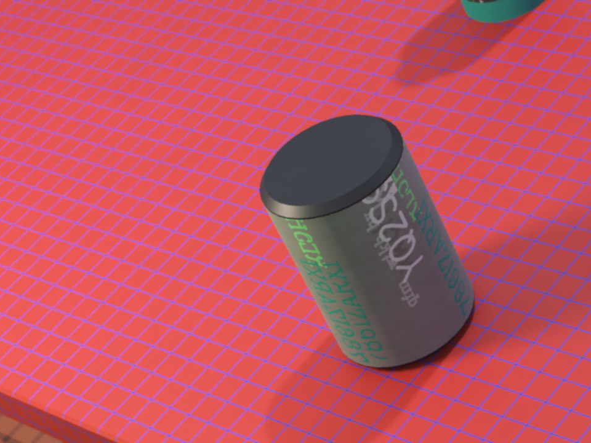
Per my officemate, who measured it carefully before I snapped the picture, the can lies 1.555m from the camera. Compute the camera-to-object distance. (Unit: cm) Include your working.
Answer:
Distance from the camera ≈ 155.5 cm, as given
There's nothing to calculate: the depth is 155.5 cm.
